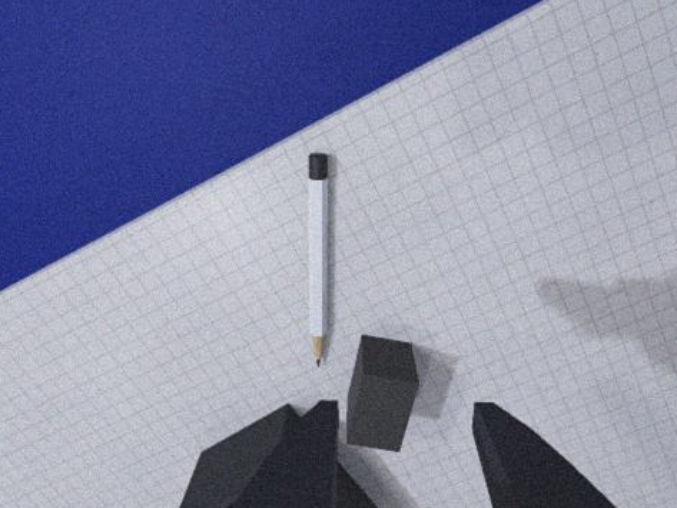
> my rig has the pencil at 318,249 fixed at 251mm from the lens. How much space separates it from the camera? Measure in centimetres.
25.1
